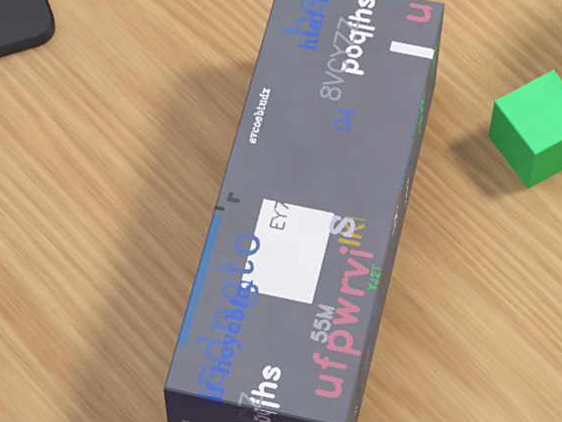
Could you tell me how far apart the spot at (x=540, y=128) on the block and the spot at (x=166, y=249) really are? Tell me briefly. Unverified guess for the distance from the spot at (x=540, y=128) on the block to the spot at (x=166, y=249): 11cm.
approx 18cm
